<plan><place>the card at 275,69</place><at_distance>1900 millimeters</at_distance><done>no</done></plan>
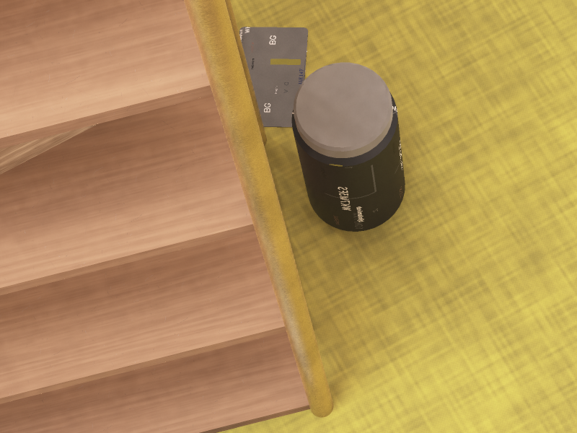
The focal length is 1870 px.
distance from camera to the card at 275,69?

1446 millimeters or so.

